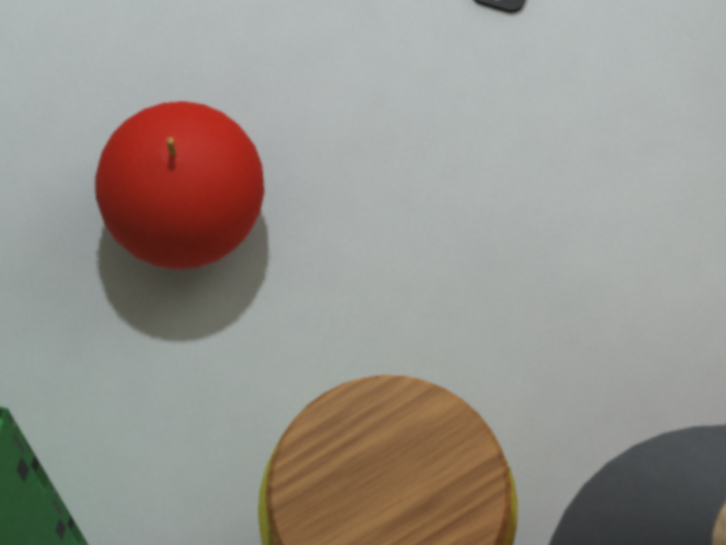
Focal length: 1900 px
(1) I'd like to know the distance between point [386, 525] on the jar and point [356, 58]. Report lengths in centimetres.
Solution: 23cm.
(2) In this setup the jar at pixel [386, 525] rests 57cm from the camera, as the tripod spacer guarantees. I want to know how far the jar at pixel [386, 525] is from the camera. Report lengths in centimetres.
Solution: 57cm.
